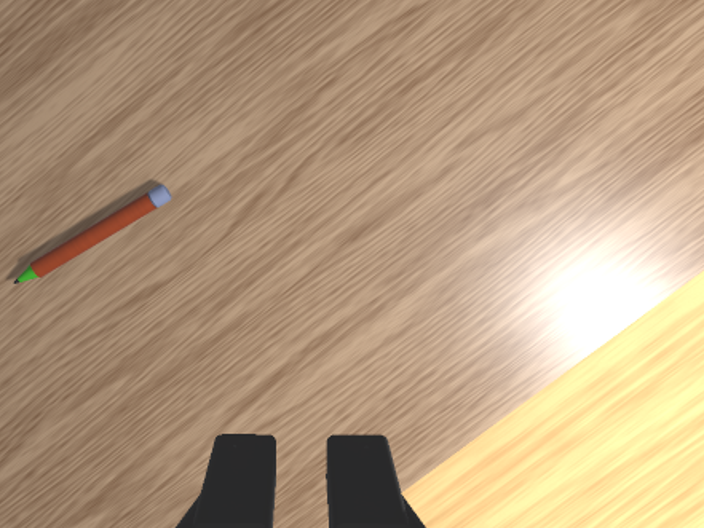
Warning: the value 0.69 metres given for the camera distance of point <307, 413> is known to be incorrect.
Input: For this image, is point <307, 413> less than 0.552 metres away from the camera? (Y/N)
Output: Y.
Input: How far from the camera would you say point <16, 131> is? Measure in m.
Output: 0.368
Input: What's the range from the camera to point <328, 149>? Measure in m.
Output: 0.381
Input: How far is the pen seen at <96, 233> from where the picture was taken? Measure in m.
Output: 0.37
